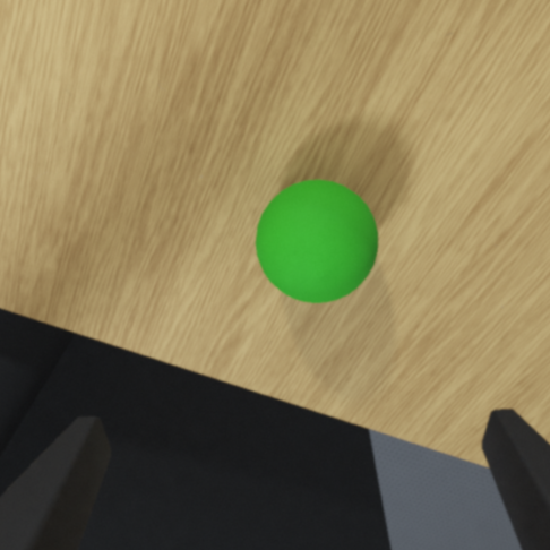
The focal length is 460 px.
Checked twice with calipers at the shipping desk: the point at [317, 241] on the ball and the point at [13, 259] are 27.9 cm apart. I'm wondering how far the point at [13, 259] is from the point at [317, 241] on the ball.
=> 27.9 cm
